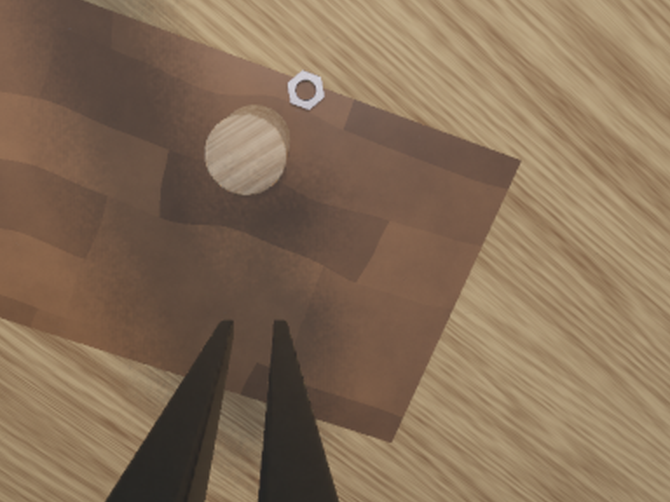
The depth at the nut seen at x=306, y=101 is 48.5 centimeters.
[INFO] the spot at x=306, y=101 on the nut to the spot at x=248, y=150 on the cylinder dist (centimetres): 8.7
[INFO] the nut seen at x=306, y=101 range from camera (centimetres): 48.5
